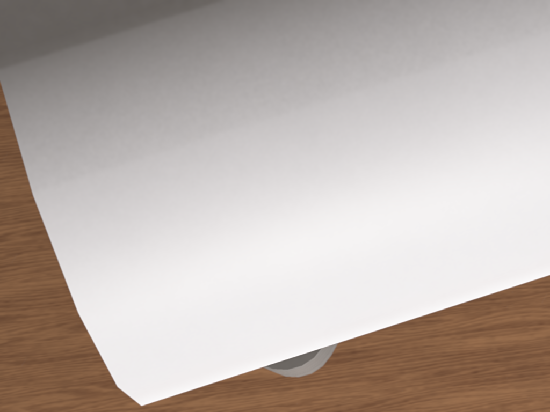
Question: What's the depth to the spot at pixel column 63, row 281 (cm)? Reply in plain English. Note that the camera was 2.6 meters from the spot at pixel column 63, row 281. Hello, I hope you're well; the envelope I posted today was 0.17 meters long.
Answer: Depth: 260 cm.

